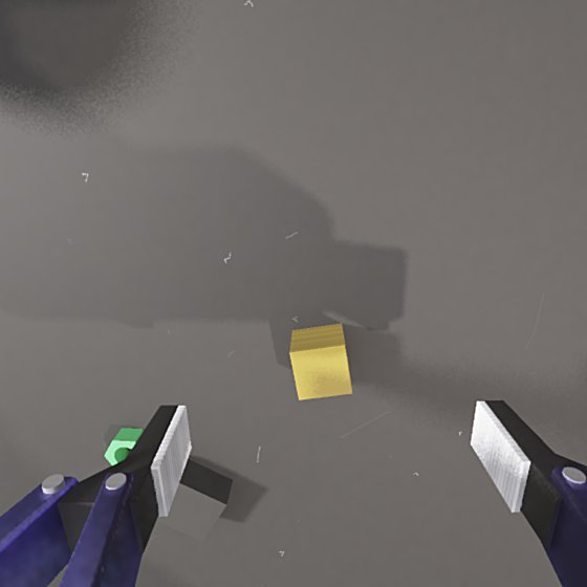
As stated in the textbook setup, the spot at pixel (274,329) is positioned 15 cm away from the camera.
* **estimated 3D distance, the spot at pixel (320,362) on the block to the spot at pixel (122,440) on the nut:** 9 cm.
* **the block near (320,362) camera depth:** 13 cm.
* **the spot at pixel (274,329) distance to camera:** 15 cm.
